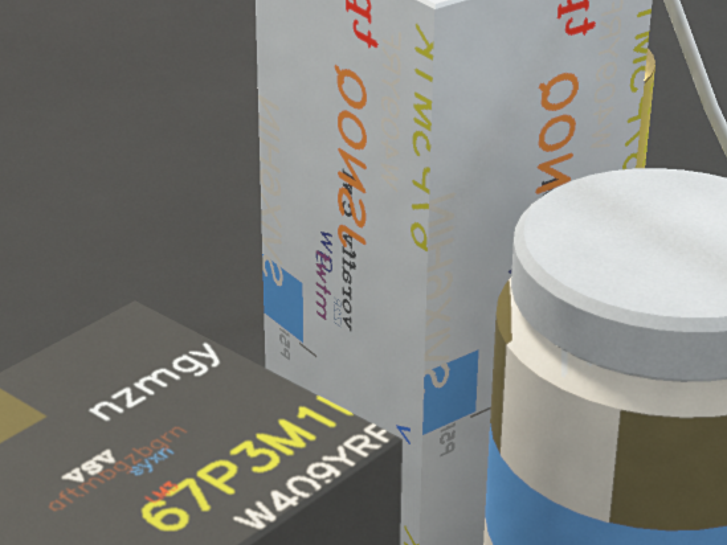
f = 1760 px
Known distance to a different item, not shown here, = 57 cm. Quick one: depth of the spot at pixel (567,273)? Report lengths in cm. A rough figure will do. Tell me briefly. Roughly 35 cm.
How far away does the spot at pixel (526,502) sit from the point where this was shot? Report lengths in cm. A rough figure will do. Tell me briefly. About 37 cm.
